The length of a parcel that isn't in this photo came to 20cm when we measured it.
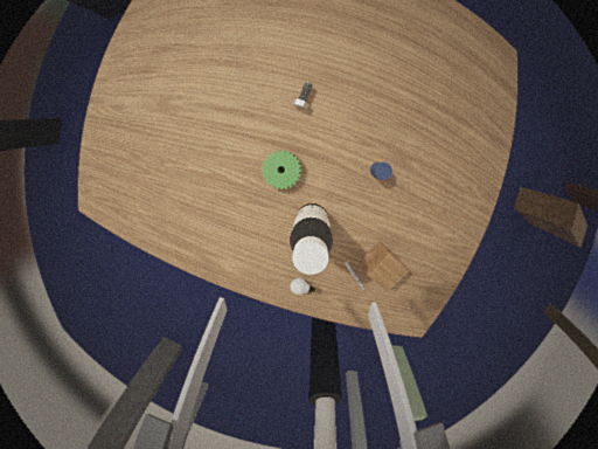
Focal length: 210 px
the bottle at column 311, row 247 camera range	17cm
